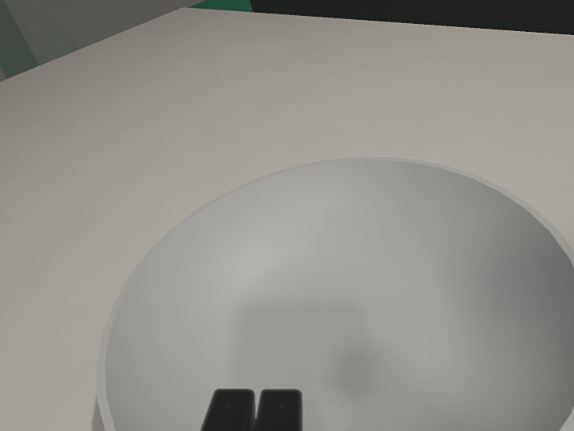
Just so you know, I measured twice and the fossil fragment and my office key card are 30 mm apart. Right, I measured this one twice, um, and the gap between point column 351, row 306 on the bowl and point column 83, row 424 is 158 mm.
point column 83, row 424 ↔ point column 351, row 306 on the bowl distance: 158 mm
